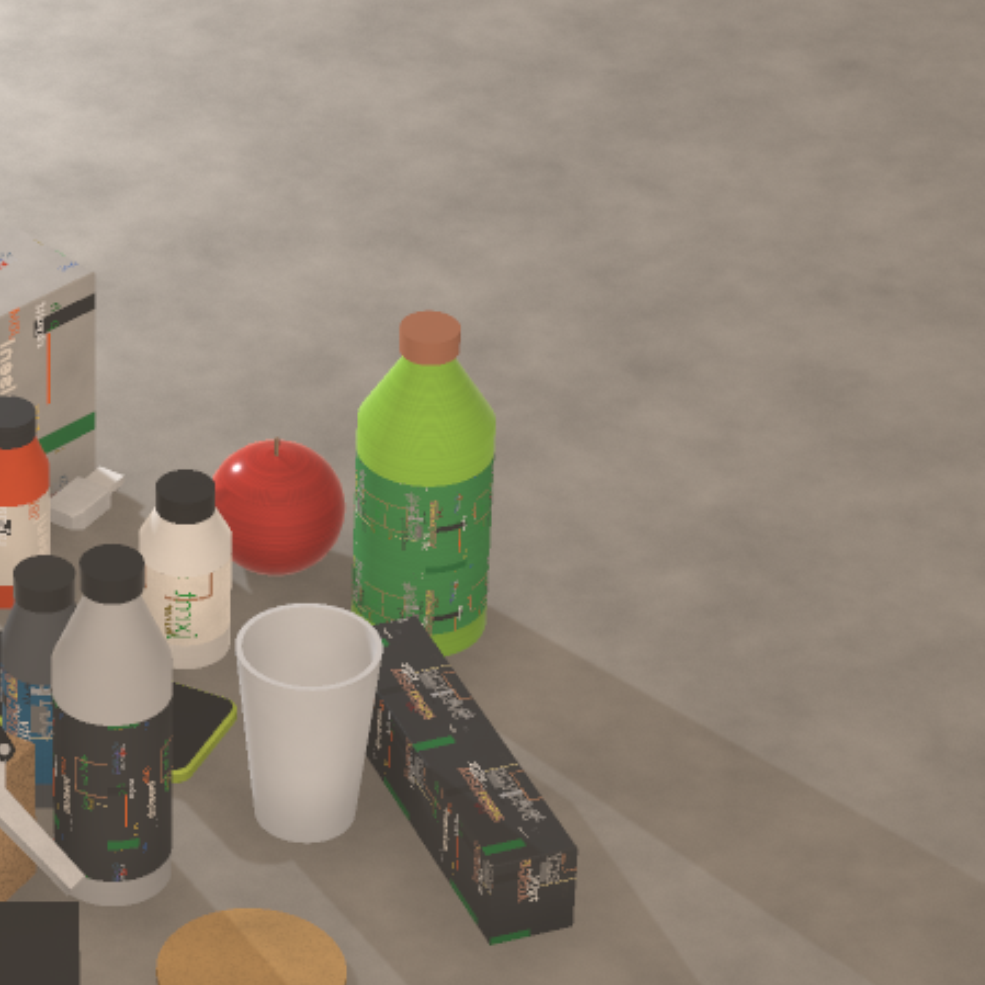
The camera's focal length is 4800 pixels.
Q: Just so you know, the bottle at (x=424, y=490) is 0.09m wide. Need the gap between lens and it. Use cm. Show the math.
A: True span = 9.0 cm, as given
Edges: (357, 479), (492, 485)
Span in pixels = √((492 − 357)² + (485 − 479)²) = 135 px
Distance = focal length × true span / span in pixels = 4800 × 9.0 / 135 = 320.0 cm
